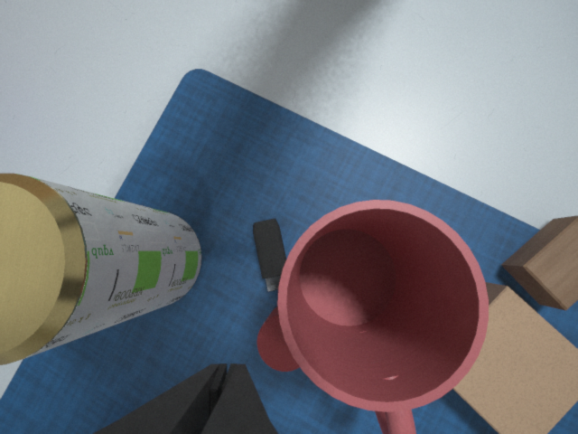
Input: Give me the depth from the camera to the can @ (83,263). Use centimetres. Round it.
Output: about 11 centimetres
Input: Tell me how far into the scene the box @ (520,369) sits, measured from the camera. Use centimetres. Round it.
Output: about 18 centimetres
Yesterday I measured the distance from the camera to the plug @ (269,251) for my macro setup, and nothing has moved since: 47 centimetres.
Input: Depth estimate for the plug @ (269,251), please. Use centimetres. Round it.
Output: 47 centimetres
